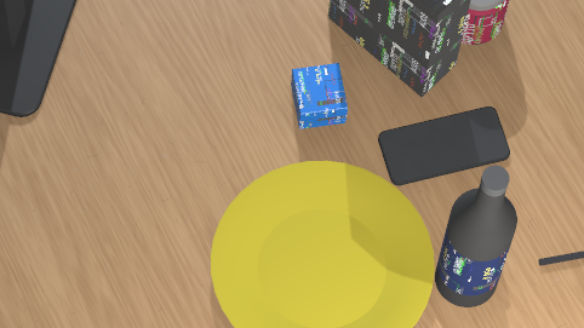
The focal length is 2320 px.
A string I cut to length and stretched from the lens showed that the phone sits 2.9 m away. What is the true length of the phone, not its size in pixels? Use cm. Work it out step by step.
Depth: about 290.0 cm, as given
Endpoints: (384, 160), (503, 131)
Span in the image = sqrt((503 - 384)^2 + (160 - 131)^2) = 122 px
True span = depth * span in the image / focal length = 290.0 * 122 / 2320 = 15.2 cm
